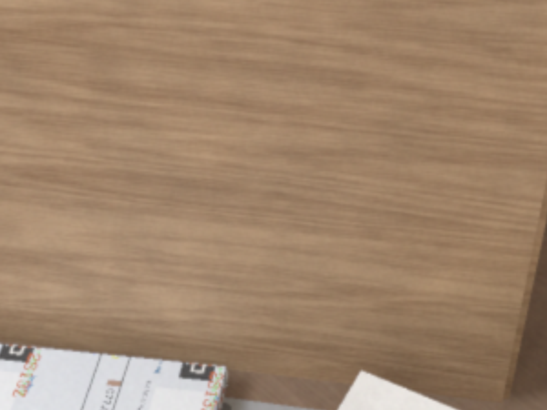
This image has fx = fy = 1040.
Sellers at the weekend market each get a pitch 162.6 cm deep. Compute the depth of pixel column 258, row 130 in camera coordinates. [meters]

0.592 m.

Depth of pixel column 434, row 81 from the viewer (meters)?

0.543 m.

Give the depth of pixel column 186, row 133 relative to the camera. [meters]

0.604 m.

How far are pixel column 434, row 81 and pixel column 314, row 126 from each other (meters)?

0.076 m.

